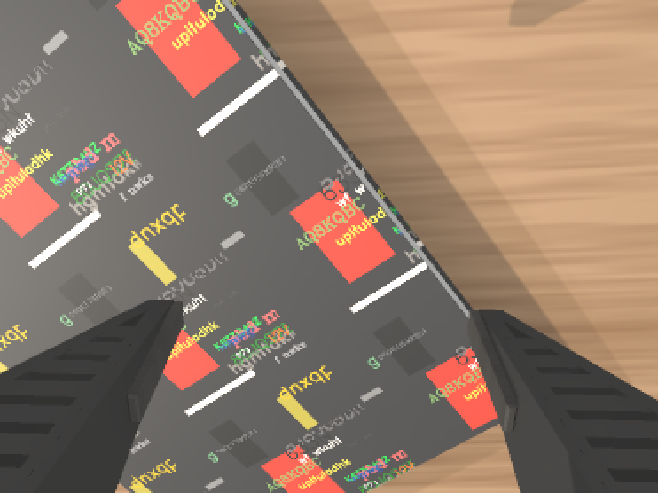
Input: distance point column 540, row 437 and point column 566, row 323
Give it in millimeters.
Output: 135
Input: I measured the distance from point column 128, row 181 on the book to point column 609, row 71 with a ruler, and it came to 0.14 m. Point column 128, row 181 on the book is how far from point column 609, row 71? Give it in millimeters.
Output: 140
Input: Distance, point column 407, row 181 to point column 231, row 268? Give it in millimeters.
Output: 60
